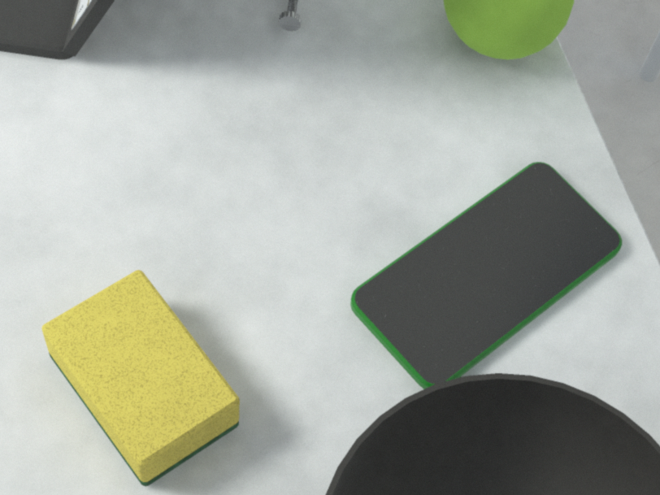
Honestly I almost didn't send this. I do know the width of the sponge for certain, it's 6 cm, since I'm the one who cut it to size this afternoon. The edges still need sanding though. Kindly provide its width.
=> 6 cm.
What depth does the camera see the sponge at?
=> ~59 cm.
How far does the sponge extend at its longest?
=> ~9 cm.
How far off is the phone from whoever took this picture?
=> ~67 cm.
